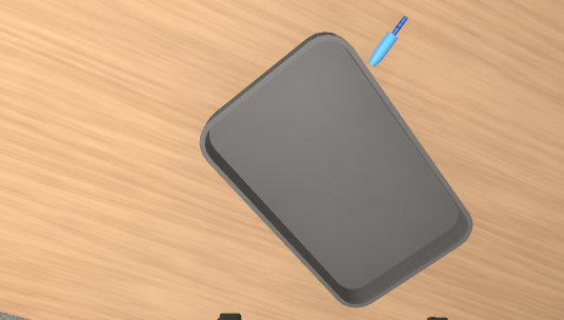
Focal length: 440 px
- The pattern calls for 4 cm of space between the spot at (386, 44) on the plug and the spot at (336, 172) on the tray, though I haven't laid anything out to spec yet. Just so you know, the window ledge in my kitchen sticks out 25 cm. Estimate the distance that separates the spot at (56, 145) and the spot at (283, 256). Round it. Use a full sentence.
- A string stretched from the spot at (56, 145) to the spot at (283, 256) would measure 19 cm.
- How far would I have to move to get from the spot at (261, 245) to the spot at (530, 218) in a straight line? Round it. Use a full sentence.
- A straight line from the spot at (261, 245) to the spot at (530, 218) would be 23 cm long.
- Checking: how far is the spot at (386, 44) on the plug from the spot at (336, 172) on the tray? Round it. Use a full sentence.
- A string stretched from the spot at (386, 44) on the plug to the spot at (336, 172) on the tray would measure 10 cm.
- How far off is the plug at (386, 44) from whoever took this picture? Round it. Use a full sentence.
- The z-distance from the camera to the plug at (386, 44) is 30 cm.
